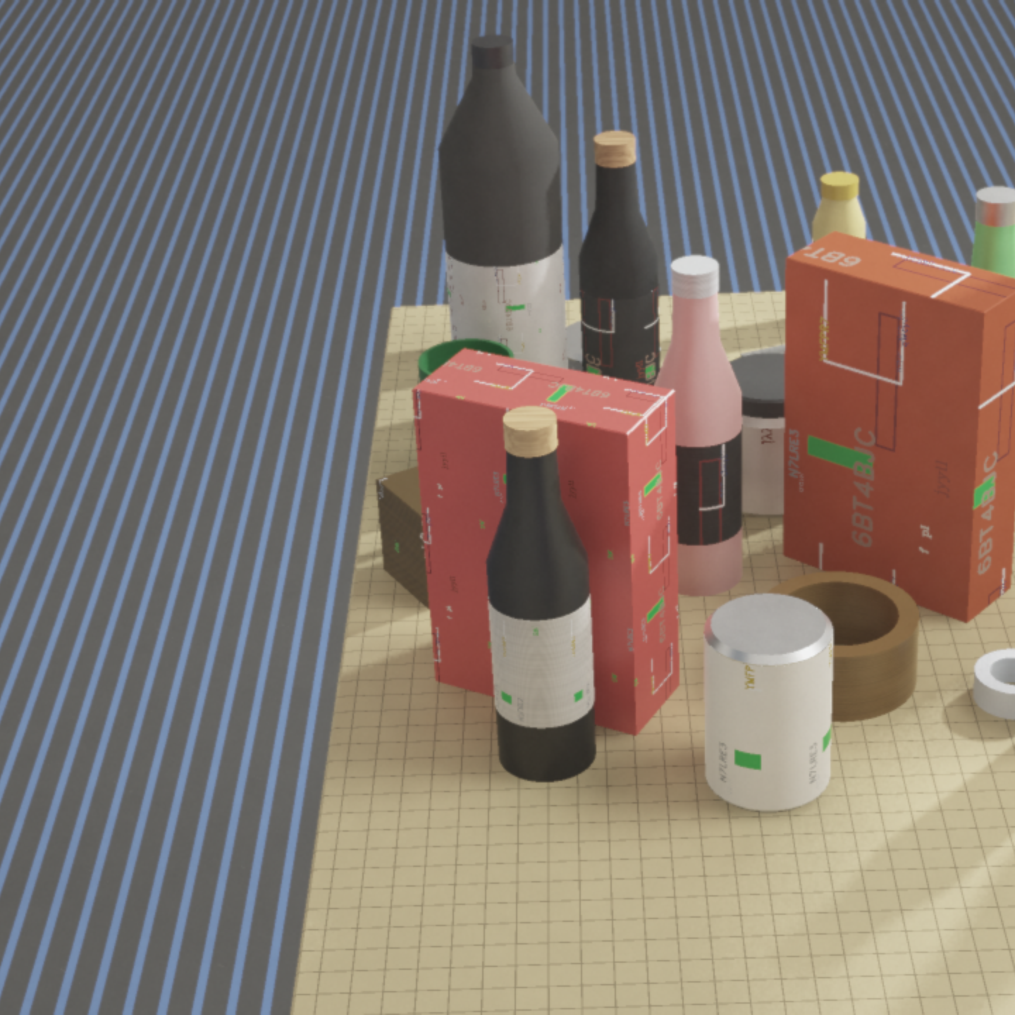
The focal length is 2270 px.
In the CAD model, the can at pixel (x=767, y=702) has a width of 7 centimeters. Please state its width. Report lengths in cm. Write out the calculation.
True size = 7.0 cm (given)
So the width is 7.0 cm.
